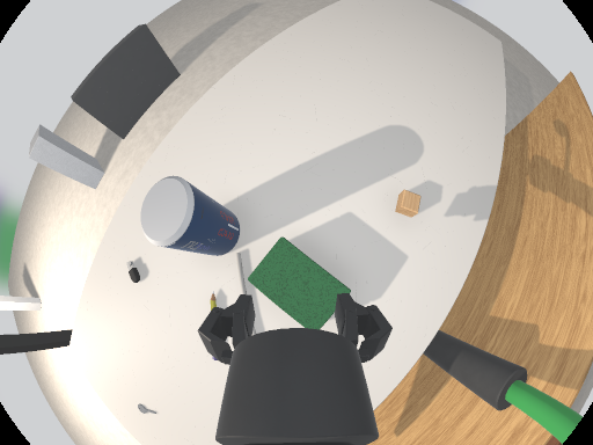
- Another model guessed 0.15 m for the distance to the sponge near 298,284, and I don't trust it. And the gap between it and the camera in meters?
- Approx. 0.222 m.
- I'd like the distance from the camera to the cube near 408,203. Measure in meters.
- Approx. 0.24 m.
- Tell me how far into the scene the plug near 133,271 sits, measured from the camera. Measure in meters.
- Approx. 0.275 m.
